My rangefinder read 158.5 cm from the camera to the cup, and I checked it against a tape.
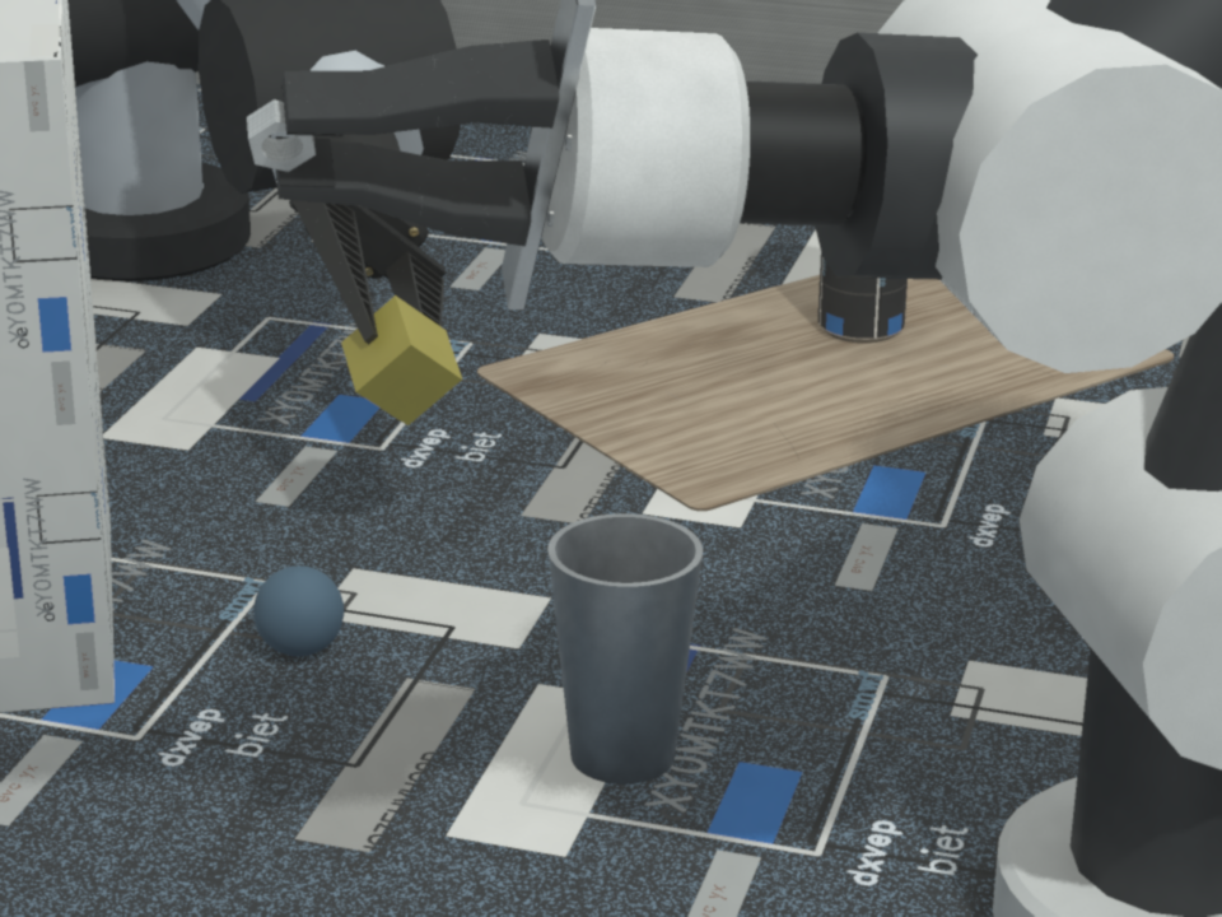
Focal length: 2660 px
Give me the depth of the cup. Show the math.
Depth ≈ 158.5 cm (as stated)
No estimate is needed, so the answer is 158.5 cm.
